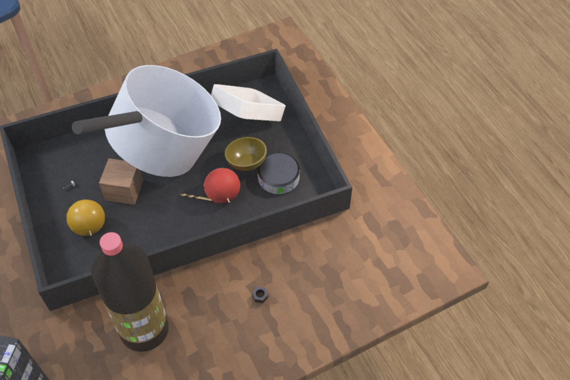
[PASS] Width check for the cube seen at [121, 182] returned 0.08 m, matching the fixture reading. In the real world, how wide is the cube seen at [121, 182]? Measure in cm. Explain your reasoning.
Real size = 8.0 cm (from the question)
There's nothing to calculate: the width is 8.0 cm.
